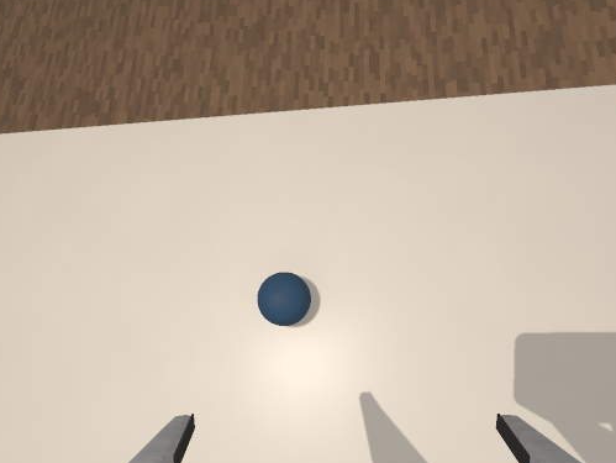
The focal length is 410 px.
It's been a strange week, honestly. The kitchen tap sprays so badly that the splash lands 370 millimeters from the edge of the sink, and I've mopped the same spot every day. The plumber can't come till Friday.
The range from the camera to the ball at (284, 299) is 303 millimeters.
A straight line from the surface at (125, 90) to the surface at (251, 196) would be 1441 millimeters long.
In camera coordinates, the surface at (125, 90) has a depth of 1565 millimeters.
